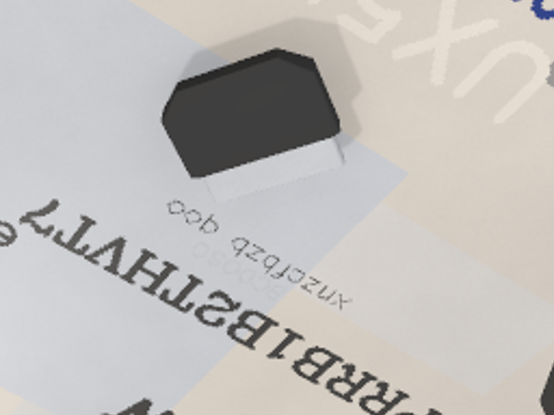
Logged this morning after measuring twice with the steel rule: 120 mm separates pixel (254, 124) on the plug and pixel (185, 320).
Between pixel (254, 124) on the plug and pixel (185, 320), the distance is 120 mm.
